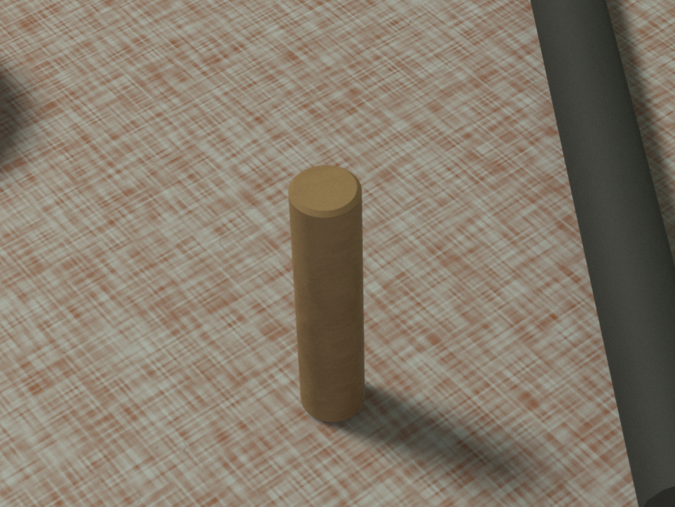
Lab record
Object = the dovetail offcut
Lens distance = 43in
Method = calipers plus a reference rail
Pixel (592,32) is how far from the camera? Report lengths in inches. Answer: The range from the camera to pixel (592,32) is 21.7in.
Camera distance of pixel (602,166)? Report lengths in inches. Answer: Pixel (602,166) sits 20.1in from the camera.
